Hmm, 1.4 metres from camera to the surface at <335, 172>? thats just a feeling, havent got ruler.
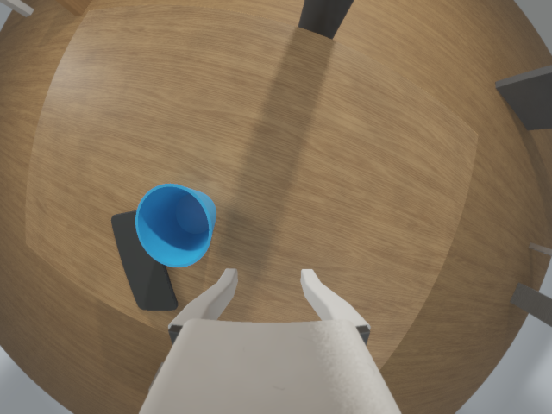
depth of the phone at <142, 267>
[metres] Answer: 0.279 metres.
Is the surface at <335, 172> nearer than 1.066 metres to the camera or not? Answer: Yes.
